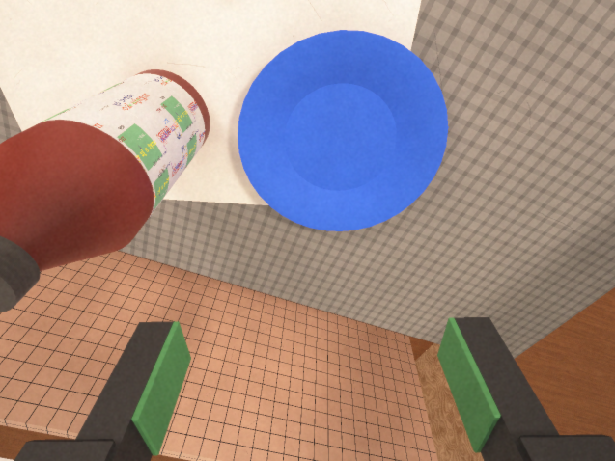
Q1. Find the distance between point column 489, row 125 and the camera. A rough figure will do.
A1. about 10 in

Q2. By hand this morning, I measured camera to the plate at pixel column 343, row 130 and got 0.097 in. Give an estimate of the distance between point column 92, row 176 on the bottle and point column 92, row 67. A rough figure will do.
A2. about 6 in

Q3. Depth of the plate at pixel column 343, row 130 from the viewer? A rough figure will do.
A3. It looks closer to 10 in, so I'd double-check that 0.097 in.

